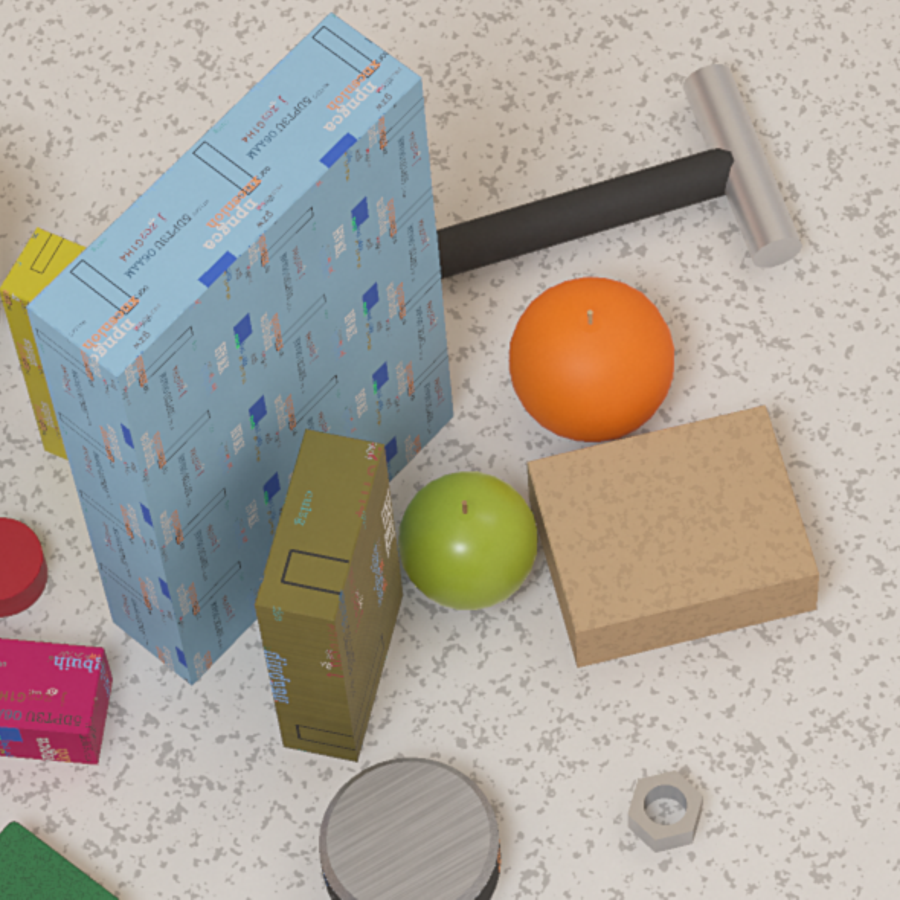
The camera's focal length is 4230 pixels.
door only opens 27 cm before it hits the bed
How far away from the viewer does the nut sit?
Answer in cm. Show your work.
Real size ≈ 3.2 cm
Endpoints: (632, 802), (697, 820)
Size in pixels = √((697 − 632)² + (820 − 802)²) = 67 px
Depth = focal length × real size ÷ size in pixels = 4230 × 3.2 ÷ 67 = 202.0 cm
